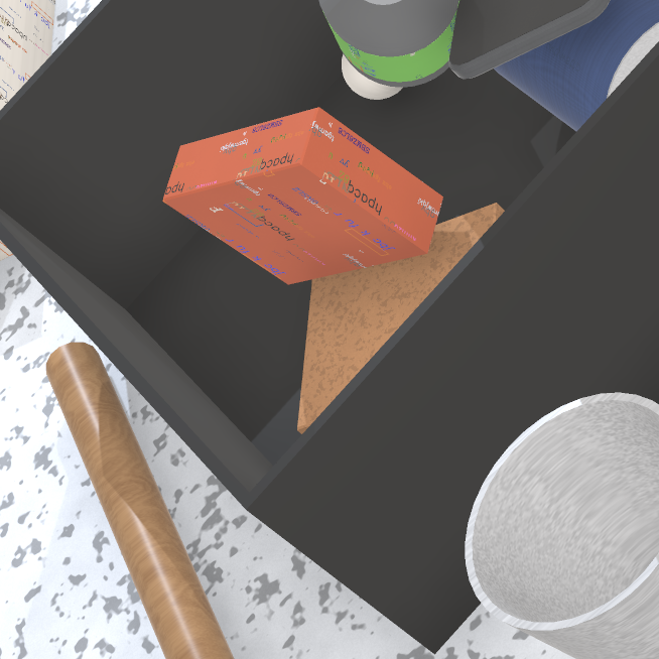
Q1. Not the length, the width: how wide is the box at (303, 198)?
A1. 90mm

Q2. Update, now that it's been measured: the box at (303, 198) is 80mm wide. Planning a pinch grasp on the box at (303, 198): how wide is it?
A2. 80mm

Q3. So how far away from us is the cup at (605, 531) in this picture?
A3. 939mm

